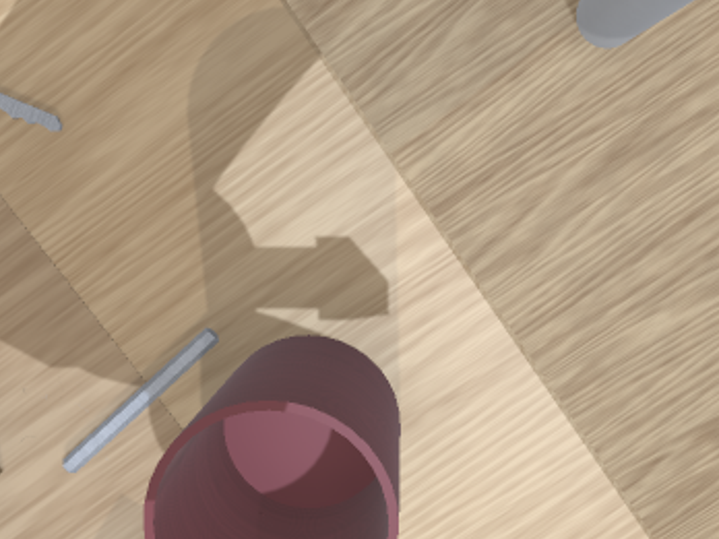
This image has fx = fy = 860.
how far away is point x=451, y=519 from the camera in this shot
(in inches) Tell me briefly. About 14.1in.
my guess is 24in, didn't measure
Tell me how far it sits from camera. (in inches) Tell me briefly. Point x=451, y=519 sits about 14.1in away.
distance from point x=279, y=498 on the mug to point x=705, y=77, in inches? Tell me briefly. About 41.5in.
